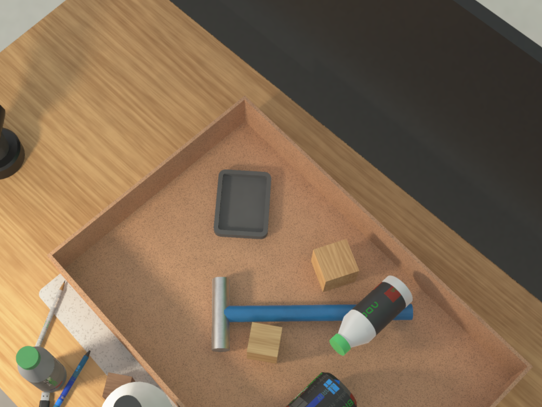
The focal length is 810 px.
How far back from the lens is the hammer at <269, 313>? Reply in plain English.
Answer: Measured from the camera, the hammer at <269, 313> is 121.6 cm away.
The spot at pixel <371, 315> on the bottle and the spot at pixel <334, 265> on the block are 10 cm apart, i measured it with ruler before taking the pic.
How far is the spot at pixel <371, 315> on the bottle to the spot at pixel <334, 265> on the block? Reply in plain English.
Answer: The vector from the spot at pixel <371, 315> on the bottle to the spot at pixel <334, 265> on the block has a length of 10 cm.
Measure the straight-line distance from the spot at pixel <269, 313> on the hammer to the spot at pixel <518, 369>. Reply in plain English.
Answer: The direct distance between the spot at pixel <269, 313> on the hammer and the spot at pixel <518, 369> works out to 37.8 cm.
